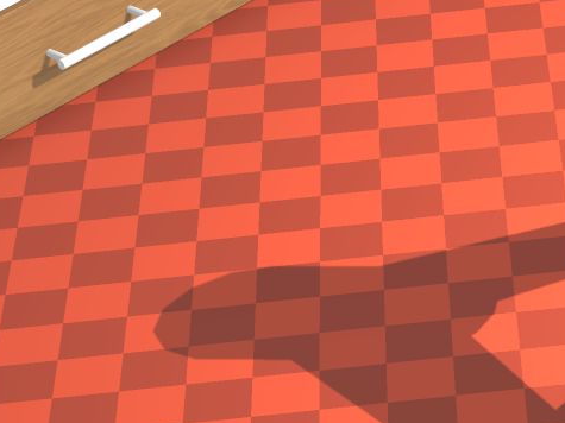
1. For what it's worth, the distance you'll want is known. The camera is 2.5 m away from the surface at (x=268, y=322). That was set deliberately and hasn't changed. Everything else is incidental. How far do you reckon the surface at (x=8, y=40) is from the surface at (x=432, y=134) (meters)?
~0.44 m
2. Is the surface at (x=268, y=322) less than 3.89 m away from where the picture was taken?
yes
